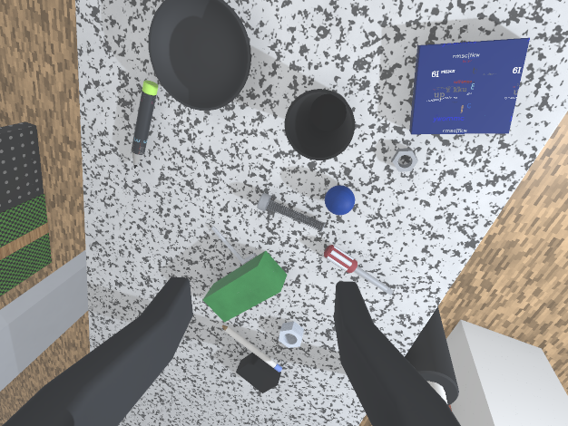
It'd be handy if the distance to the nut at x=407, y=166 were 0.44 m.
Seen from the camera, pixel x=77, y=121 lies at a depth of 1.531 m.
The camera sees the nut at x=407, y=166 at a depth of 0.415 m.
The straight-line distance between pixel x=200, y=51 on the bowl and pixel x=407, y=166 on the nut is 0.295 m.
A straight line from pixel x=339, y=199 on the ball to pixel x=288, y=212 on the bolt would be 0.083 m long.
